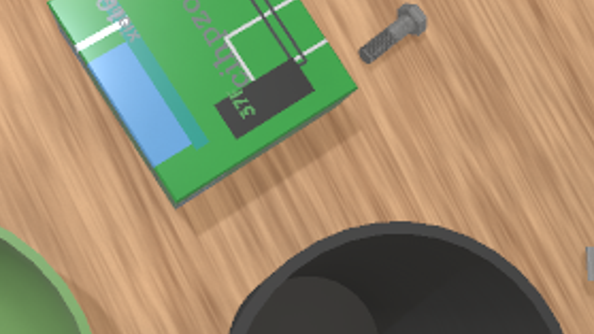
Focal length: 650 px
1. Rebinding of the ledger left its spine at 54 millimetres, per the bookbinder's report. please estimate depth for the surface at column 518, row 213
280 millimetres
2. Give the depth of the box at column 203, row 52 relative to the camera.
227 millimetres
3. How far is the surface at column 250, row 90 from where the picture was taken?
229 millimetres
